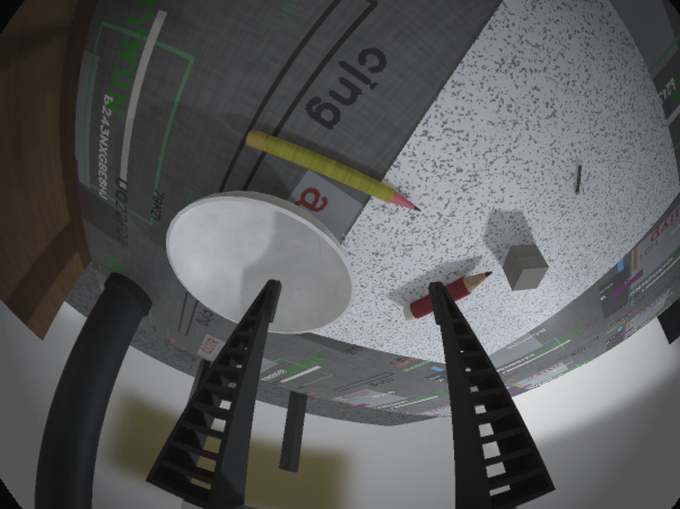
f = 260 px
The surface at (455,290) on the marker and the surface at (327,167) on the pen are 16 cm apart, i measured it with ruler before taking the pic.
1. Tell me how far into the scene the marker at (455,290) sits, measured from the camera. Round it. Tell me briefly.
22 cm from the camera.
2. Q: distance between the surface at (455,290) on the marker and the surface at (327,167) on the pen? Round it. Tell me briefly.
It comes to 16 cm.
